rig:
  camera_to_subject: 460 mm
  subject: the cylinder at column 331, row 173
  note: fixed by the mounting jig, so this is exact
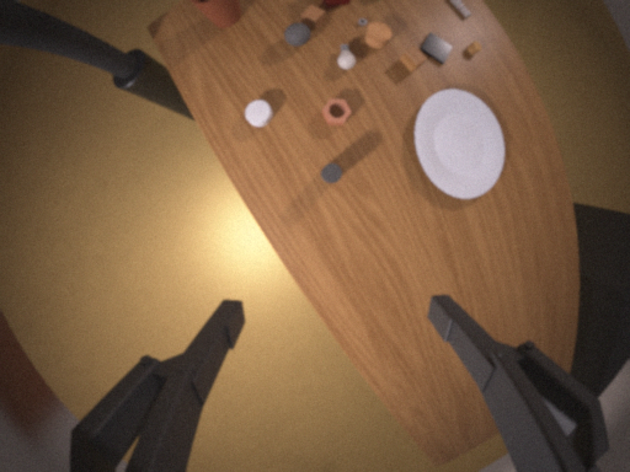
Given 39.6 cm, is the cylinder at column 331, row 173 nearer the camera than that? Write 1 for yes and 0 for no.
0
